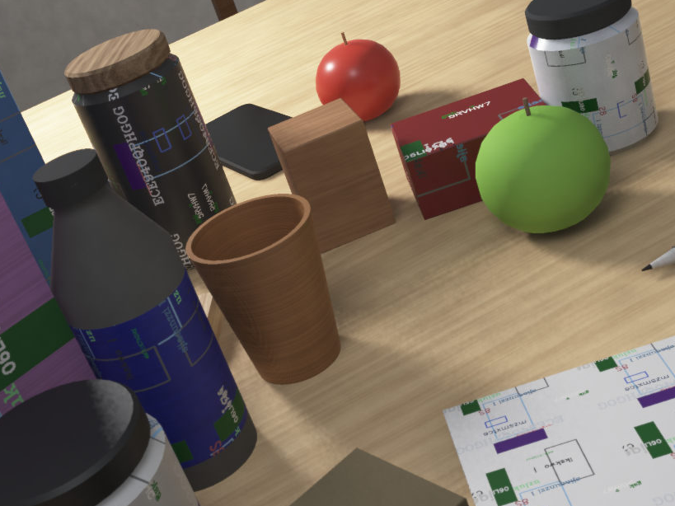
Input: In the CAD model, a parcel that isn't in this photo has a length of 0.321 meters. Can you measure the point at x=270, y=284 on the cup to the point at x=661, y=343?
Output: 0.185 meters
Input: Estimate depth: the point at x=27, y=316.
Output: 0.466 meters
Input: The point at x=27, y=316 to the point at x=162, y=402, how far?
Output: 0.074 meters
